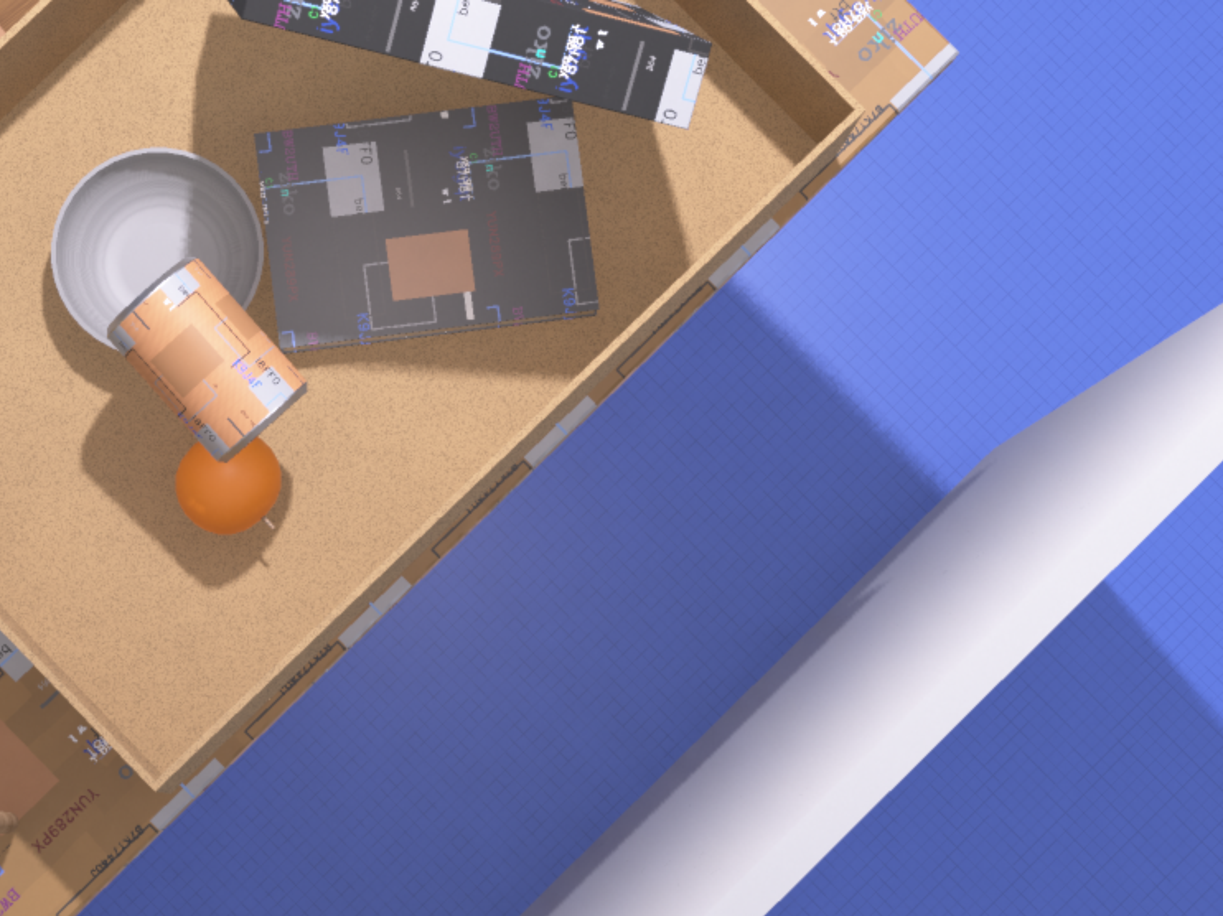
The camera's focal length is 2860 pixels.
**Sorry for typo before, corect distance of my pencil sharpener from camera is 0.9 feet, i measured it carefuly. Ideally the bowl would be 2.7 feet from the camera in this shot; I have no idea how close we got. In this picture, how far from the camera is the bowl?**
Approximately 6.1 feet

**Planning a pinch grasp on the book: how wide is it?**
Approximately 0.5 feet

